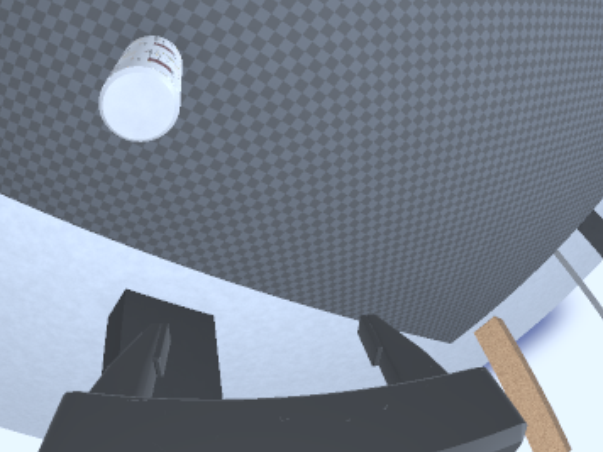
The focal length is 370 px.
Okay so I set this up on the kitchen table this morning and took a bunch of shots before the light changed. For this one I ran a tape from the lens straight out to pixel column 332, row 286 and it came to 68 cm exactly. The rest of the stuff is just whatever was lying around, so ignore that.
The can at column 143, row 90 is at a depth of 25.2 cm.
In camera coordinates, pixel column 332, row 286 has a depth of 68 cm.
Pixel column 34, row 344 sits 185.7 cm from the camera.
